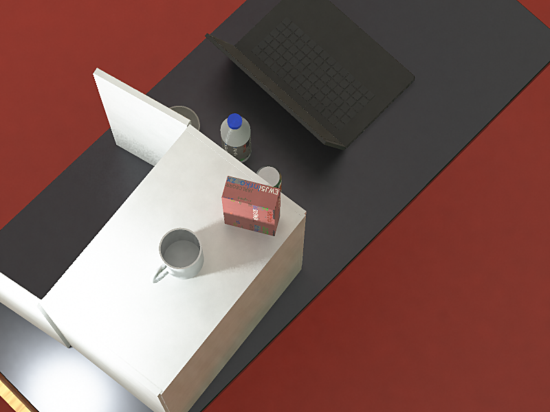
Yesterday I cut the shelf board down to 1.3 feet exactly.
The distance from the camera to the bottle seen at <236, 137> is 10 feet.
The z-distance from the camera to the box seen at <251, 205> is 8 feet.
